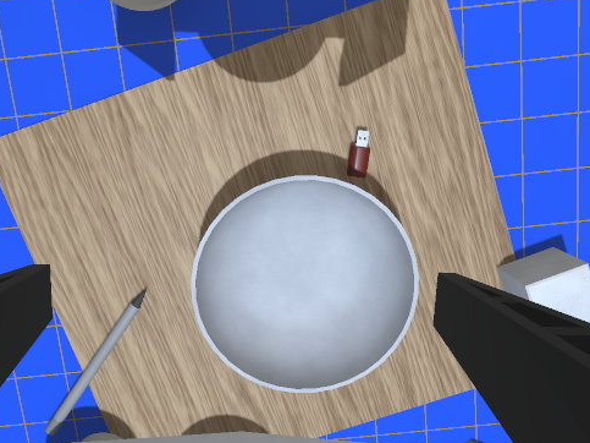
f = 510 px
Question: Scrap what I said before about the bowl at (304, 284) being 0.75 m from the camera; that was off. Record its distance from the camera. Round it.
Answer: 0.4 m

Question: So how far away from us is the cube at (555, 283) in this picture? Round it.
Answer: 0.37 m

